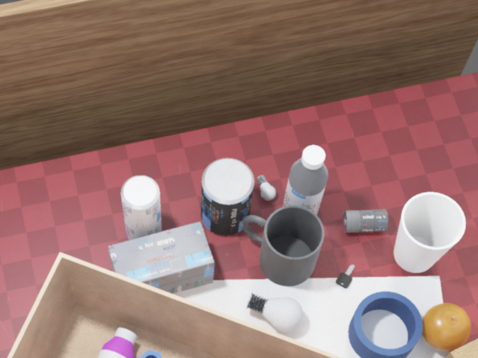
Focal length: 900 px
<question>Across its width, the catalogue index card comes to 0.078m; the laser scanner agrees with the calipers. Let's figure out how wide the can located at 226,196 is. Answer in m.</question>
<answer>0.07m</answer>
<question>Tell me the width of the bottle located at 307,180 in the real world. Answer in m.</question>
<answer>0.05m</answer>
